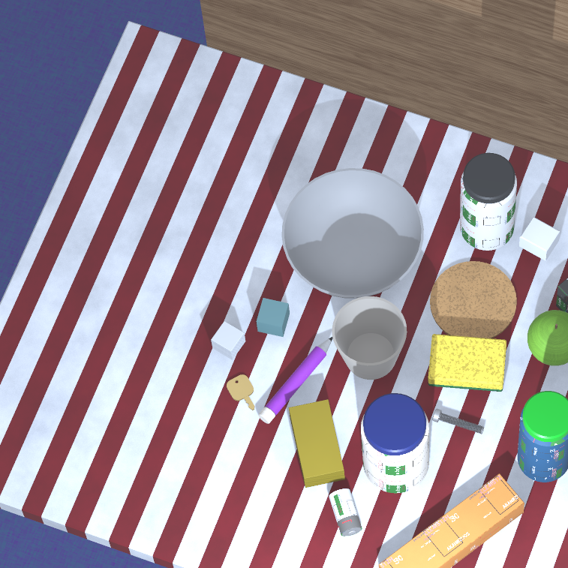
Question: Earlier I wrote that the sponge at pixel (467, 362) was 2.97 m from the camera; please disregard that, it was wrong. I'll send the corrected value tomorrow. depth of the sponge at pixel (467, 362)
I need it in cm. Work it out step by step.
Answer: Actual size ≈ 6.2 cm
Endpoints: (465, 388), (469, 337)
Size in pixels = sqrt((469 - 465)^2 + (388 - 337)^2) = 51 px
Focal length ≈ 2860 px
Depth = focal length * actual size / size in pixels = 2860 * 6.2 / 51 = 347.7 cm
